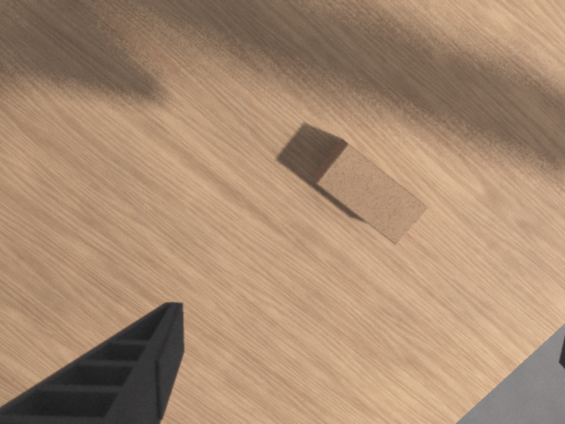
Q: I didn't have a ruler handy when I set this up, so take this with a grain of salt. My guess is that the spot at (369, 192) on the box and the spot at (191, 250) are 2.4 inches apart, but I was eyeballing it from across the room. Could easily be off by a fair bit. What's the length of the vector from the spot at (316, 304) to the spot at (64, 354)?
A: Around 7.2 inches
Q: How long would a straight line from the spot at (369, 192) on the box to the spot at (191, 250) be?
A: Around 4.9 inches
